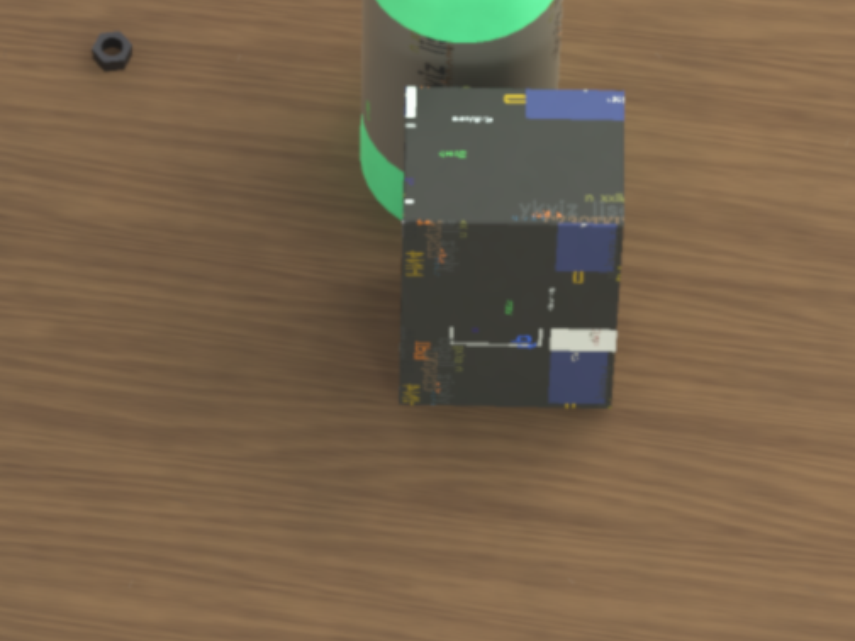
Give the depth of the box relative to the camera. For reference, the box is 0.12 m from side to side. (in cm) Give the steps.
Actual size ≈ 12.0 cm (from the question)
Endpoints: (403, 245), (622, 249)
Size in the image = √((622 − 403)² + (249 − 245)²) = 219 px
Focal length ≈ 7260 px
Depth = focal length × actual size / size in the image = 7260 × 12.0 / 219 = 397.8 cm
